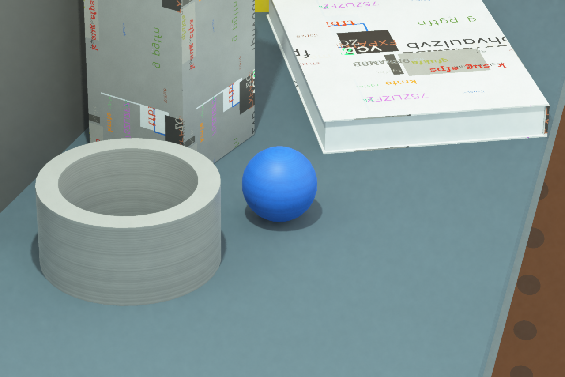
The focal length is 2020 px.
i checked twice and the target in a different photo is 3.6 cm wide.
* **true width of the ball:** 4.2 cm.
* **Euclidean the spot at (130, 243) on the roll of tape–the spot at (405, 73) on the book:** 28.5 cm.
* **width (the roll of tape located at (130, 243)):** 9.8 cm.
